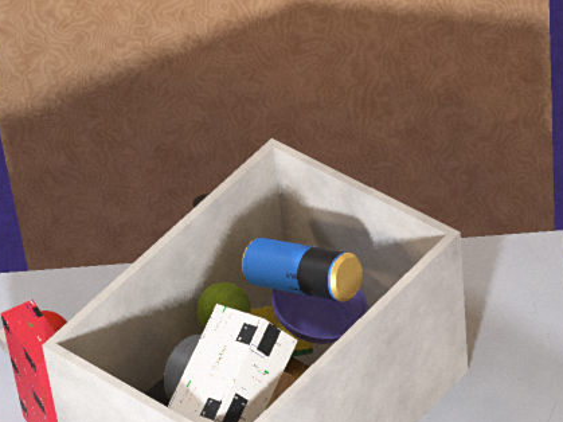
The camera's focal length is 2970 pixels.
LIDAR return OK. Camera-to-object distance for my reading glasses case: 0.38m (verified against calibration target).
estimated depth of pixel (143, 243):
3.9m
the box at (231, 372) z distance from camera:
3.04m
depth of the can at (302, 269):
3.19m
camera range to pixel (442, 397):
3.29m
